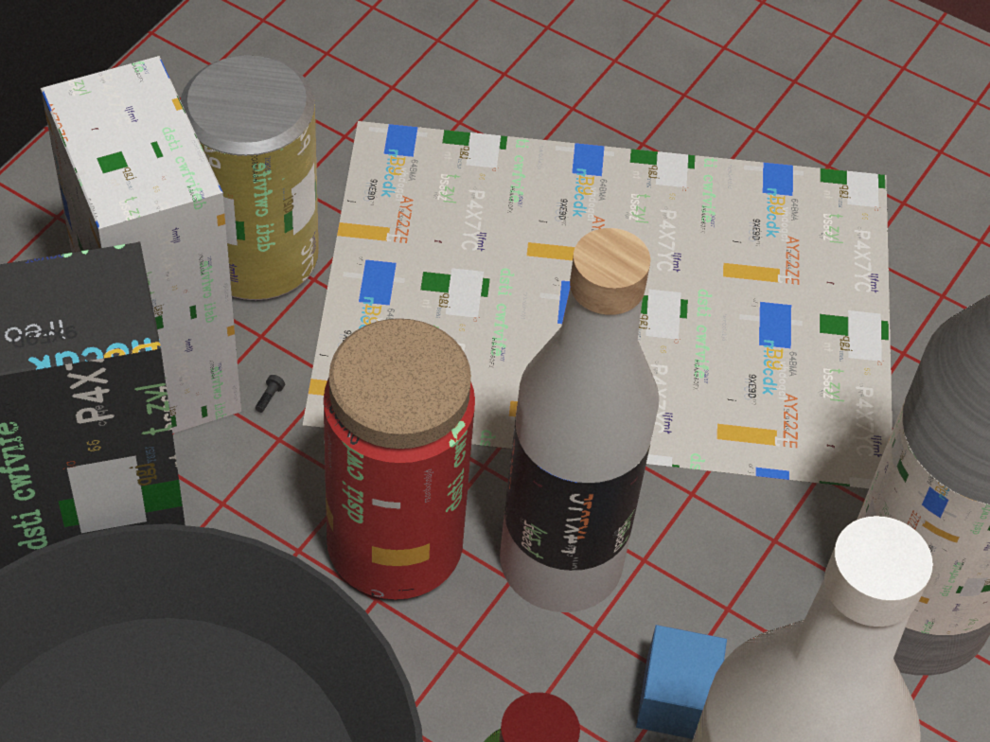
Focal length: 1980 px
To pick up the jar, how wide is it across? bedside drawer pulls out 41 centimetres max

Close to 6.4 centimetres.

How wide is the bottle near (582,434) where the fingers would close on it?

Looks like 5.8 centimetres.

